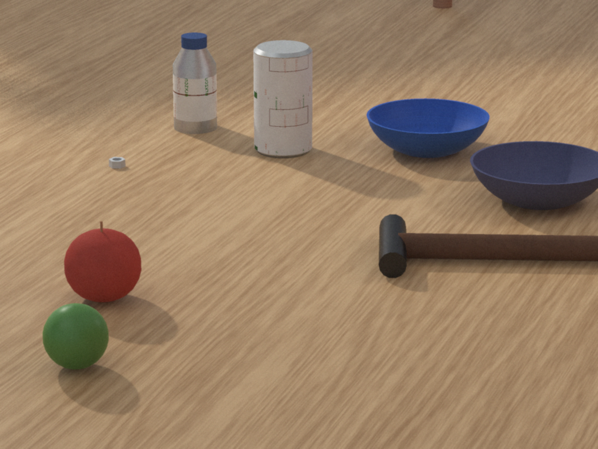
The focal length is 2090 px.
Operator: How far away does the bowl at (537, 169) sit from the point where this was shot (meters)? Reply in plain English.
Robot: I'd estimate 2.27 m.
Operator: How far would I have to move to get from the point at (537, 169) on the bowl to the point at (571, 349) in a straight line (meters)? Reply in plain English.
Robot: Roughly 0.46 m in a straight line.
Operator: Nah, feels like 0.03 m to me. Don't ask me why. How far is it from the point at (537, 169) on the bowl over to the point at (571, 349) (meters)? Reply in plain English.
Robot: They're about 0.46 m apart.
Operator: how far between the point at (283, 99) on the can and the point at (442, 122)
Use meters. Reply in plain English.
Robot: I get 0.21 m.
